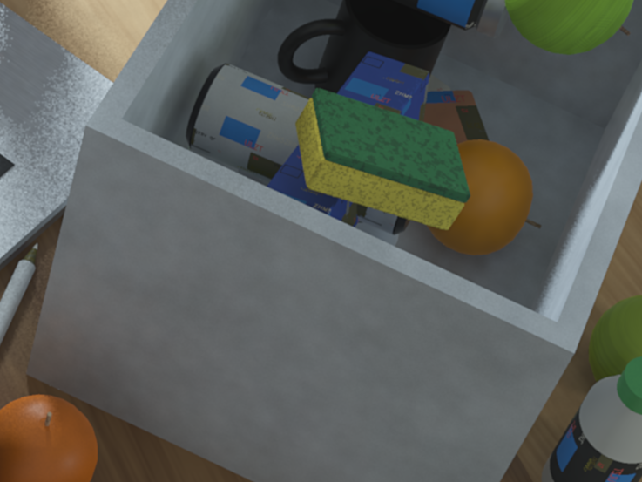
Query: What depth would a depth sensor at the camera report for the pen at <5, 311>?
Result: It's roughly 48.6 inches from the lens.
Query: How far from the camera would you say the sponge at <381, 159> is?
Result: 44.7 inches, roughly.
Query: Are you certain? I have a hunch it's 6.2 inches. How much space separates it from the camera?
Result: That's 44.7 inches.
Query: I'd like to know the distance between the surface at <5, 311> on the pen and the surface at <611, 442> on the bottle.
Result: It comes to 13.7 inches.
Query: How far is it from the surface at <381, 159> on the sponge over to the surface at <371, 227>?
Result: About 4.3 inches.
